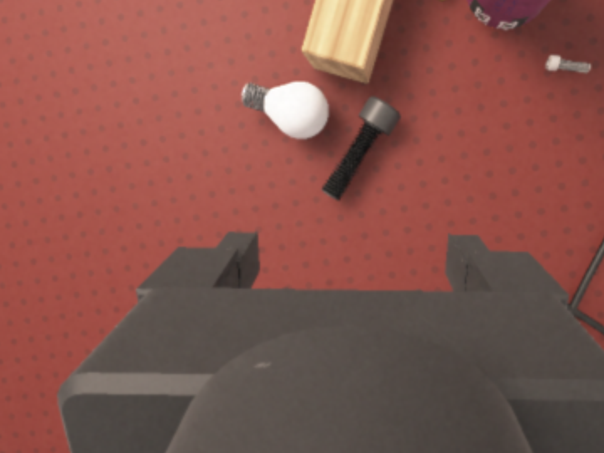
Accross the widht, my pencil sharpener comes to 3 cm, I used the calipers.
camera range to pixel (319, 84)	29 cm
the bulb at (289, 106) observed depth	26 cm
